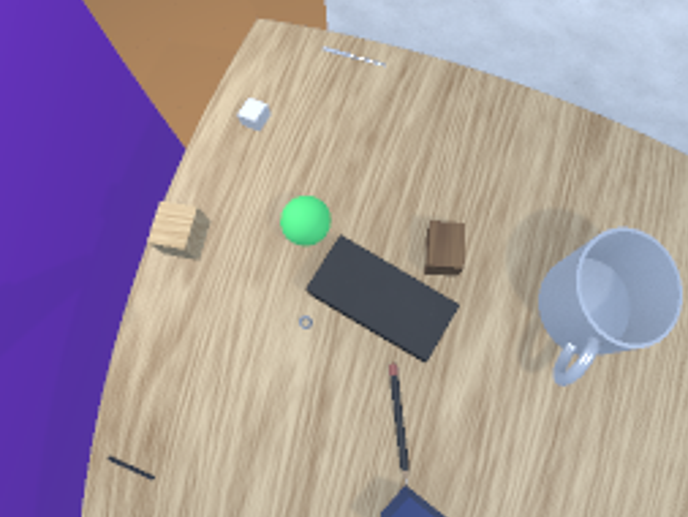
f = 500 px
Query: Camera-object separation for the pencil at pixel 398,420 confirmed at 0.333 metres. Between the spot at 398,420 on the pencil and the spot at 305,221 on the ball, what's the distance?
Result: 0.152 metres
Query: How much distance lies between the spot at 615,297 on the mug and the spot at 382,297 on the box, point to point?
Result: 0.185 metres
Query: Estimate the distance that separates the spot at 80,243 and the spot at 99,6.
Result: 1.105 metres
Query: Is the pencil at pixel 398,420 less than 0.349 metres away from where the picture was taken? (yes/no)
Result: yes
